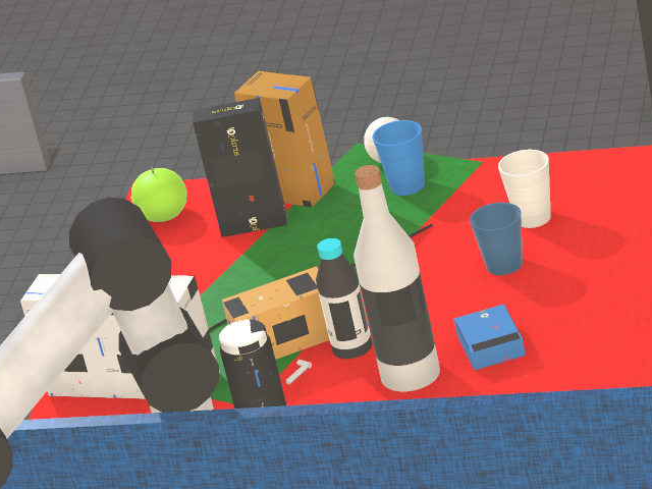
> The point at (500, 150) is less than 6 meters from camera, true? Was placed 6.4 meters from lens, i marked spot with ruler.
No
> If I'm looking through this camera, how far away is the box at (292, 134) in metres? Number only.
4.3
